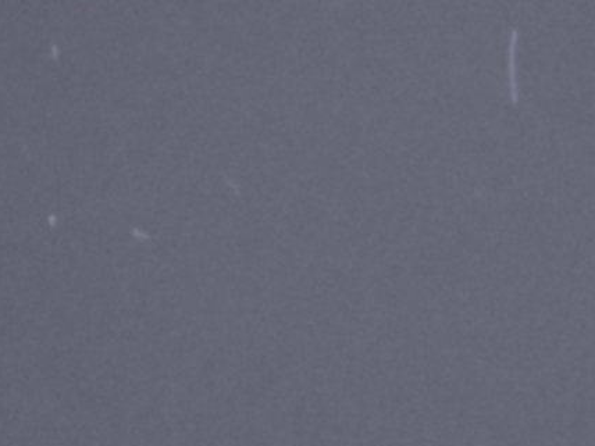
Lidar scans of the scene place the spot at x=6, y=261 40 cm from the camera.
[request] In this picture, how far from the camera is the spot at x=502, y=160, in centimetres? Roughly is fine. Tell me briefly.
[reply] The z-distance from the camera to the spot at x=502, y=160 is 41 cm.
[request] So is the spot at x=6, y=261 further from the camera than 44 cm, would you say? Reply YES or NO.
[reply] NO.
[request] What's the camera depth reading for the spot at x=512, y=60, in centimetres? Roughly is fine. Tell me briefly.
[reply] The spot at x=512, y=60 has a depth from the camera of 41 cm.
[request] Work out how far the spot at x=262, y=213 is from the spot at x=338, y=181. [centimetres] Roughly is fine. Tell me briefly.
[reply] A string stretched from the spot at x=262, y=213 to the spot at x=338, y=181 would measure 1 cm.
